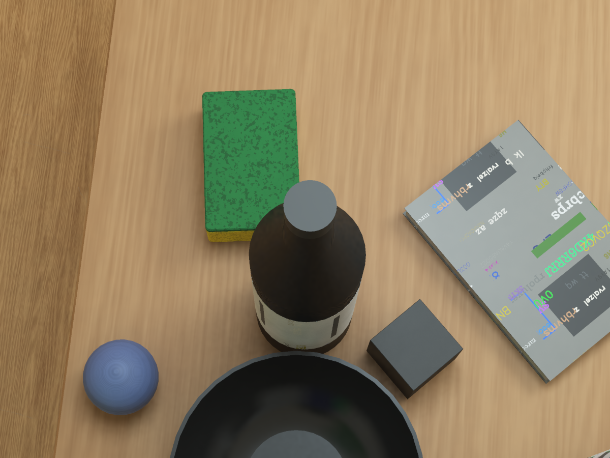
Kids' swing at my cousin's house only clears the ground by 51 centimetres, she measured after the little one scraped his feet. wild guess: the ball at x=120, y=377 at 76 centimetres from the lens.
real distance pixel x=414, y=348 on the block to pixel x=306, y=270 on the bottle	20 centimetres
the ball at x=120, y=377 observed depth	94 centimetres
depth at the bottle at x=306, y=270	78 centimetres
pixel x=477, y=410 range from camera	99 centimetres
